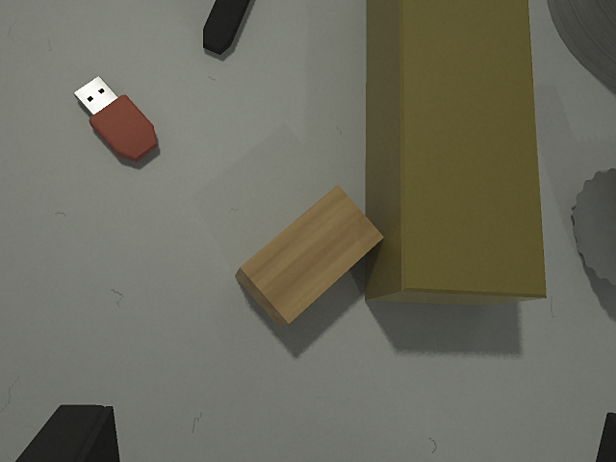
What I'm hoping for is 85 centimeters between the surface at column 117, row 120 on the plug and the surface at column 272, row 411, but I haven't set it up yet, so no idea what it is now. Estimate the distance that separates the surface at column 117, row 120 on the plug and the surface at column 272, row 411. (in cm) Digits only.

12.5

